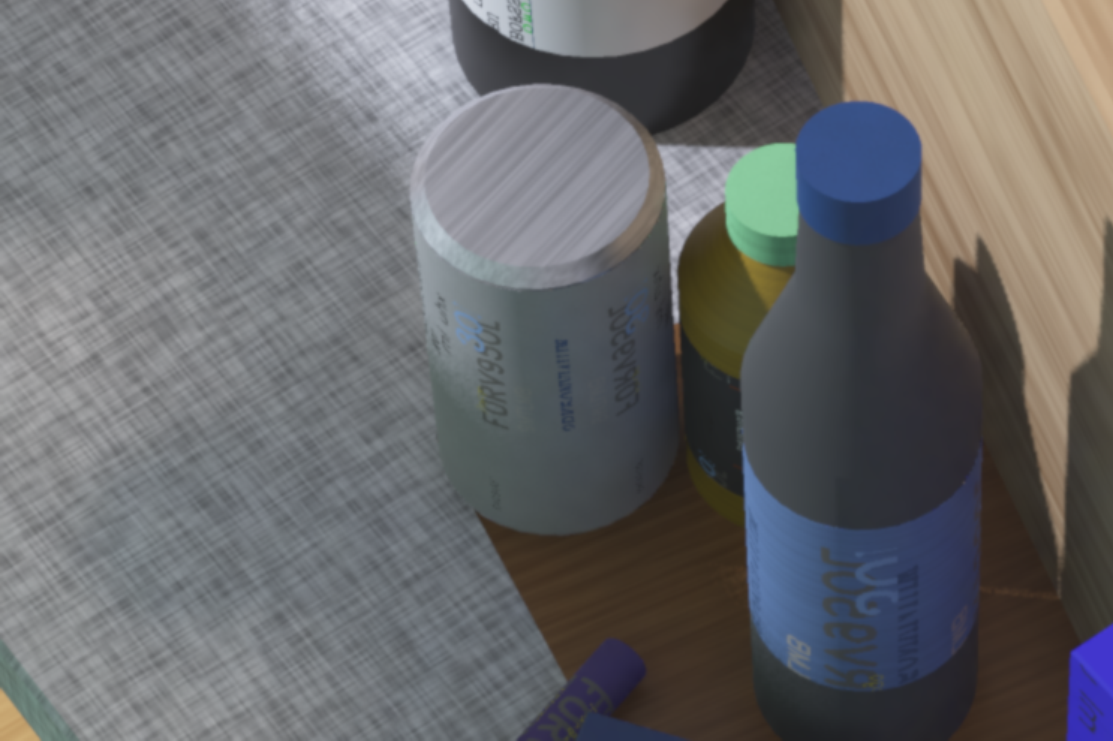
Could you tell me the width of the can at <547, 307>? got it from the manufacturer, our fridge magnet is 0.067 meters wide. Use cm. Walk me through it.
Distance from the camera ≈ 152.8 cm
Opposite edges: (424, 324), (671, 296)
Size in pixels = √((671 - 424)² + (324 - 296)²) = 249 px
Focal length ≈ 5850 px
Physical size = distance from the camera × size in pixels / focal length = 152.8 × 249 / 5850 = 6.5 cm
